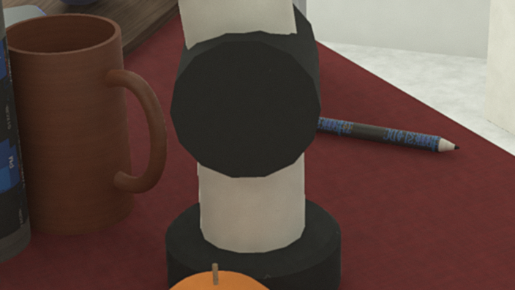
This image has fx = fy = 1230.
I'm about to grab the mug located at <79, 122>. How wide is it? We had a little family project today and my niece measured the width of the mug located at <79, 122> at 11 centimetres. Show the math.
True size ~ 11.0 cm (your figure)
There's nothing to calculate: the width is 11.0 cm.
